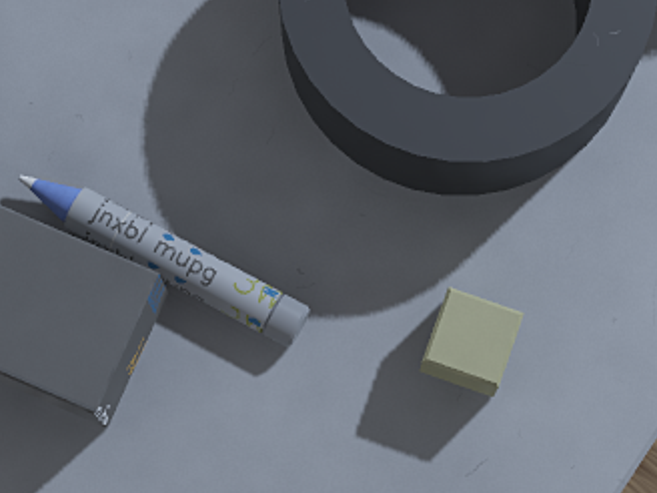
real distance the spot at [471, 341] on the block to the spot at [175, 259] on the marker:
96 mm
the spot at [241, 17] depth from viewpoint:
723 mm
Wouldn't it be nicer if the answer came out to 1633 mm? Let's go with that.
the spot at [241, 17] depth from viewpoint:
723 mm
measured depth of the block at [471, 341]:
677 mm
